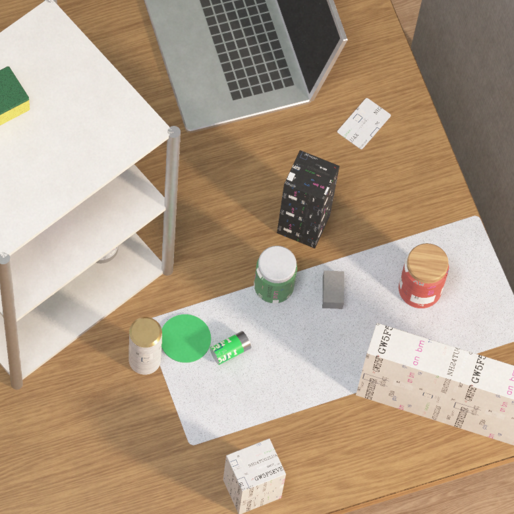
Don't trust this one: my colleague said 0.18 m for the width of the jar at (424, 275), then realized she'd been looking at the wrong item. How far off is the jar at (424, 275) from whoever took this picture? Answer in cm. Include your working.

True size ~ 7.1 cm
Edge pixels: (403, 270), (445, 281)
Size in pixels = sqrt((445 - 403)**2 + (281 - 270)**2) = 43 px
Focal length ~ 2460 px
Depth = focal length * true size / size in pixels = 2460 * 7.1 / 43 = 406.2 cm
